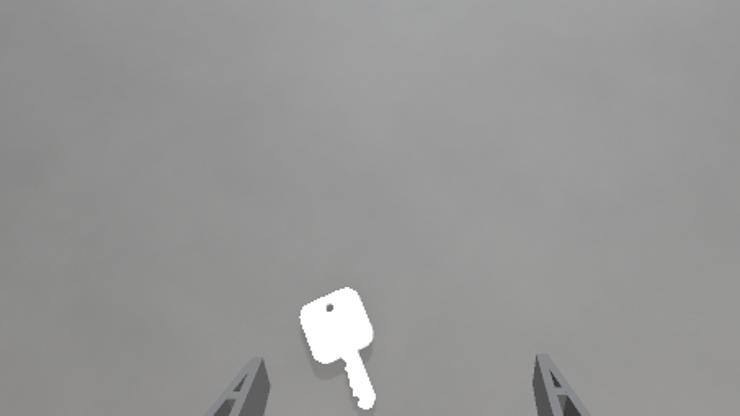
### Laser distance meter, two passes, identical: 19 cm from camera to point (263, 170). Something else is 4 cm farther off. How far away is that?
23 cm

